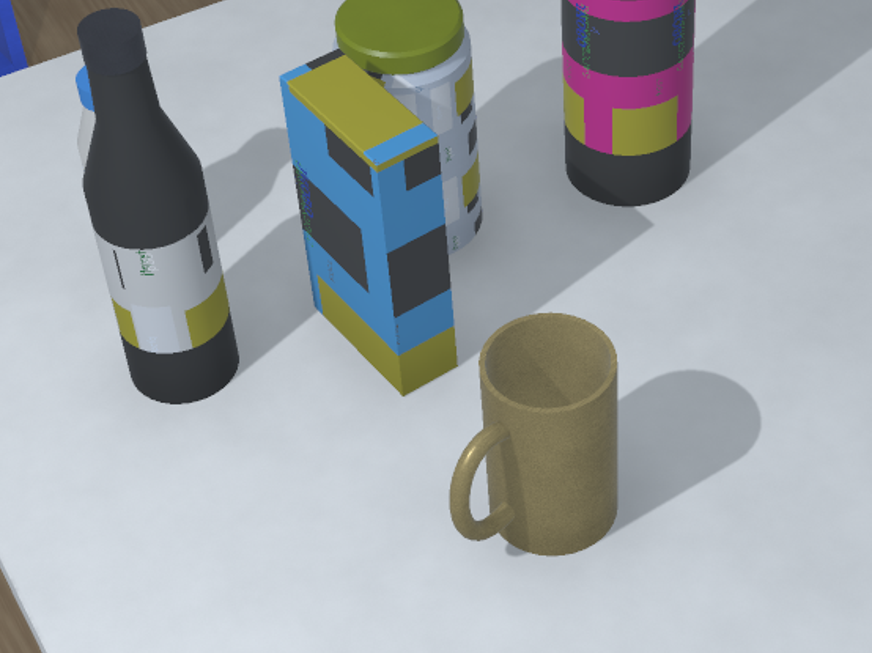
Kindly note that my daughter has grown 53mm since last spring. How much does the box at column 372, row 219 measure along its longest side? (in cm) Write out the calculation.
Distance from the camera ≈ 106.9 cm
Edges: (351, 60), (403, 396)
Size in pixels = sqrt((403 - 351)^2 + (396 - 60)^2) = 340 px
Focal length ≈ 2040 px
Actual size = distance from the camera * size in pixels / focal length = 106.9 * 340 / 2040 = 17.8 cm
